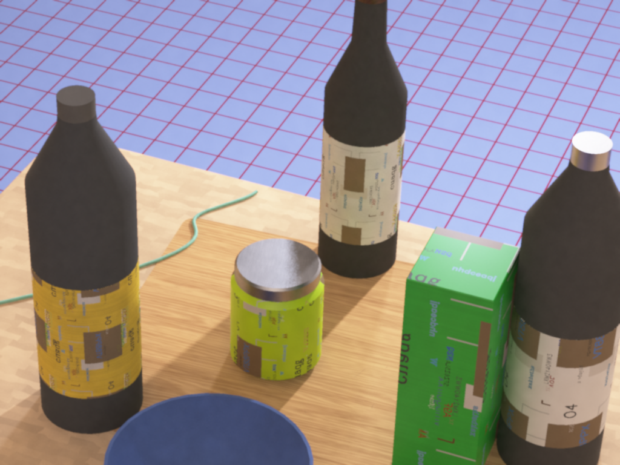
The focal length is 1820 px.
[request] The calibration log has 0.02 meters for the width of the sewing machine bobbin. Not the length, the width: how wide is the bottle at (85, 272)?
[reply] 0.09 meters.
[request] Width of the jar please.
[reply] 0.08 meters.
